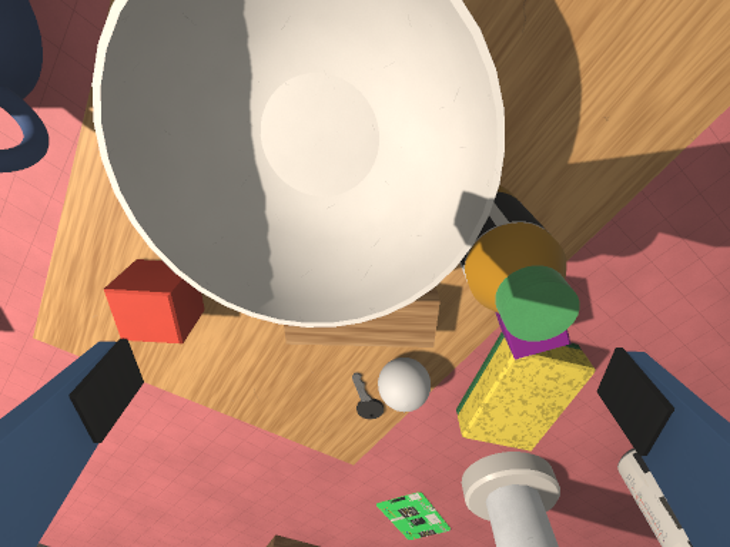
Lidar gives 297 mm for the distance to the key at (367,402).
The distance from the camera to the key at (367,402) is 297 mm.
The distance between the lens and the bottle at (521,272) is 144 mm.
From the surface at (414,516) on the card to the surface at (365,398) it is 181 mm.
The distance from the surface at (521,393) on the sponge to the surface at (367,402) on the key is 113 mm.
